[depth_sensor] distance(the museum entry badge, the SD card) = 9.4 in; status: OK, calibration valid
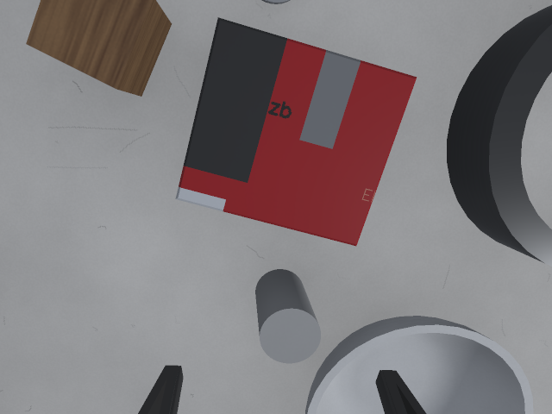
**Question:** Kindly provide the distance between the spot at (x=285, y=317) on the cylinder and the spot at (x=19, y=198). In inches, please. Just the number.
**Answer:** 4.4

